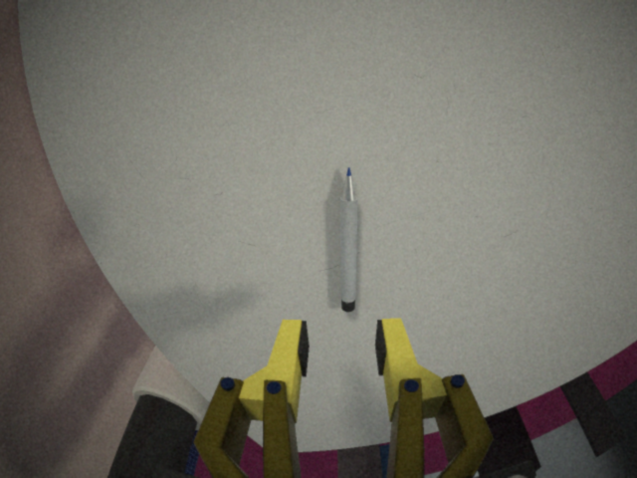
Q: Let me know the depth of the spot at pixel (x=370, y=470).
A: approx. 53.9 inches
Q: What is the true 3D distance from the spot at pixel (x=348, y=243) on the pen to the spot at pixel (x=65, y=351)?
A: approx. 20.6 inches
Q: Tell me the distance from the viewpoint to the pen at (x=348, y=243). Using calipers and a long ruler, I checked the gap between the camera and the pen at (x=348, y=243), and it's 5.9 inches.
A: 5.9 inches
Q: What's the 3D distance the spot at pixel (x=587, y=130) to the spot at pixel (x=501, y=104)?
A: approx. 2.9 inches
